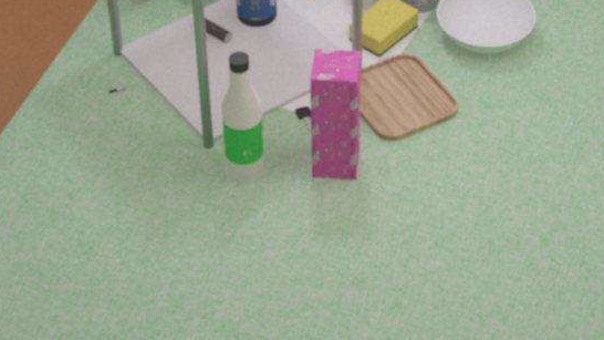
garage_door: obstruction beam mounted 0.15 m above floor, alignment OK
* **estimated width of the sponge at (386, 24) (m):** 0.08
